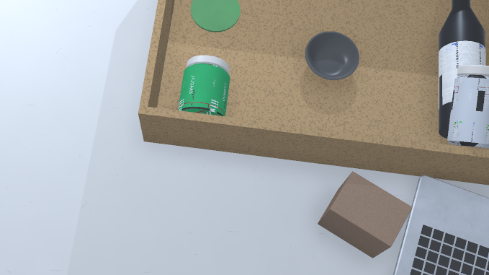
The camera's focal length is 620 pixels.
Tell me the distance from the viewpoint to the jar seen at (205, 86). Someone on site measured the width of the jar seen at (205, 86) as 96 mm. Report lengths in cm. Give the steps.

Actual span = 9.6 cm, as given
Endpoints: (182, 81), (228, 87)
Apparent span = sqrt((228 - 182)**2 + (87 - 81)**2) = 46 px
Distance from the camera = focal length * actual span / apparent span = 620 * 9.6 / 46 = 129.4 cm
